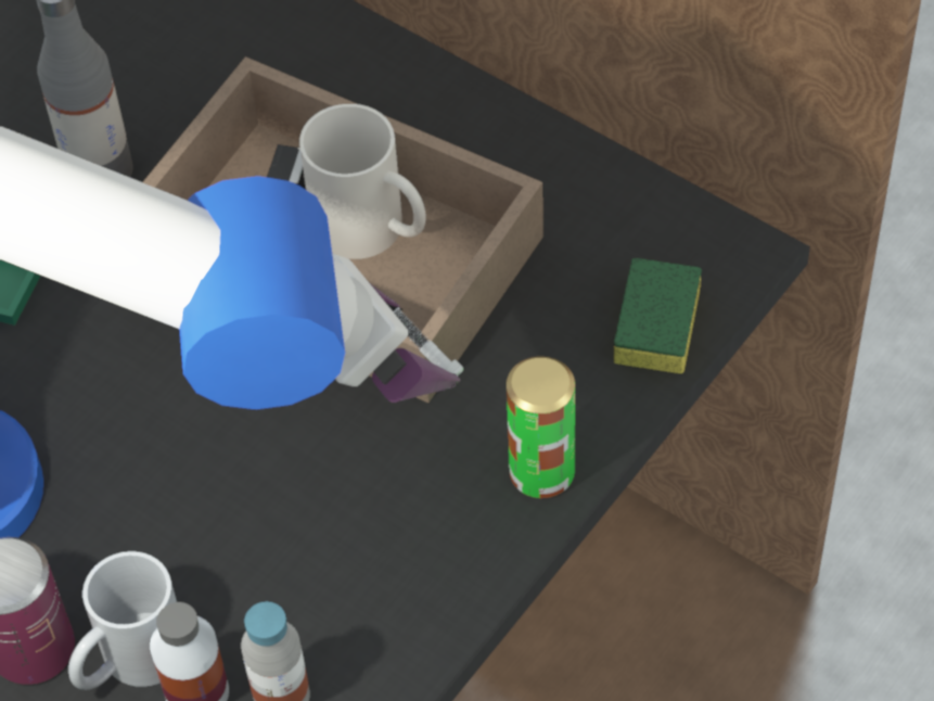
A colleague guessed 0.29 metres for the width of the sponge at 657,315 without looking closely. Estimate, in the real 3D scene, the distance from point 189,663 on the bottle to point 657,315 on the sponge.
0.51 metres
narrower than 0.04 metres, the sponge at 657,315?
no
